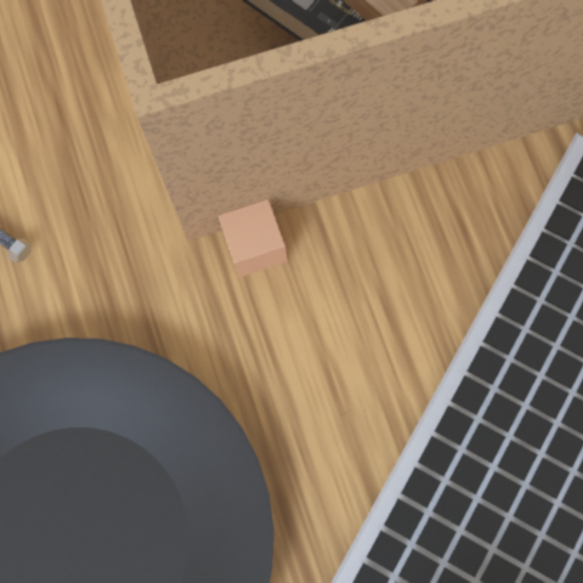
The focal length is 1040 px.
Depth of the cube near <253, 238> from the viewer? About 57.6 cm
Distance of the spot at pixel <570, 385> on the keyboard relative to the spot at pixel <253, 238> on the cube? About 19.1 cm
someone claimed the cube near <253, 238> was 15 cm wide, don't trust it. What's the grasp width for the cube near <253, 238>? About 3 cm
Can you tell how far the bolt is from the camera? About 60.1 cm
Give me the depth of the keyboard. About 56.4 cm
